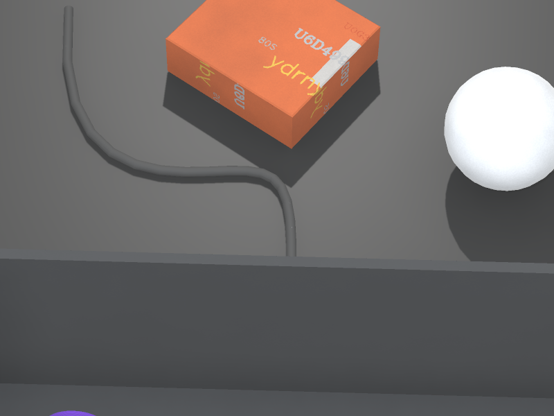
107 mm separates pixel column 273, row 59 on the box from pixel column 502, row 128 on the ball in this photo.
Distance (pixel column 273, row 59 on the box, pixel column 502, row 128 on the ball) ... 107 mm
